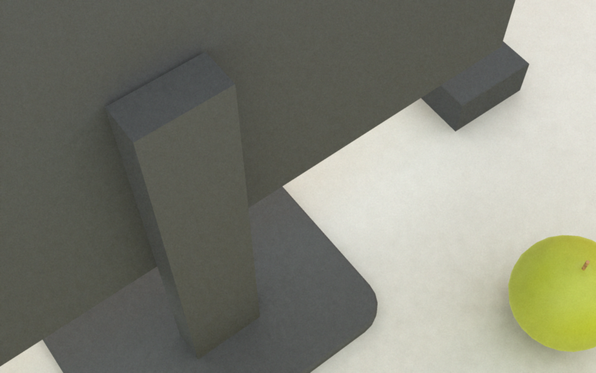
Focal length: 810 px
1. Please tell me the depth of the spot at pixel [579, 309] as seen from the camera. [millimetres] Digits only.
545
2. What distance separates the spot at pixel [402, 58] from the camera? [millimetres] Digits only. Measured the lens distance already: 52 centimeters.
520
